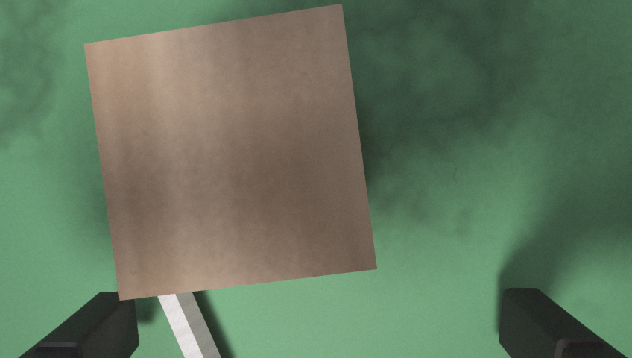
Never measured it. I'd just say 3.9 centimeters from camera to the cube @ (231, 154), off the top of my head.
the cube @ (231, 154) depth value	4.9 centimeters.
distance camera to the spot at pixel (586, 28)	8.3 centimeters.
